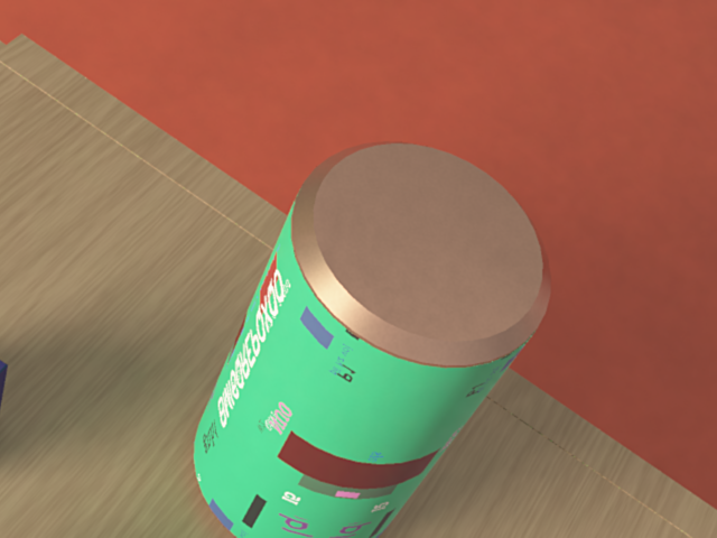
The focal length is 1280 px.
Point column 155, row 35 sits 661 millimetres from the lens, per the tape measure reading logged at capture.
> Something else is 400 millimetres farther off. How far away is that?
1061 millimetres
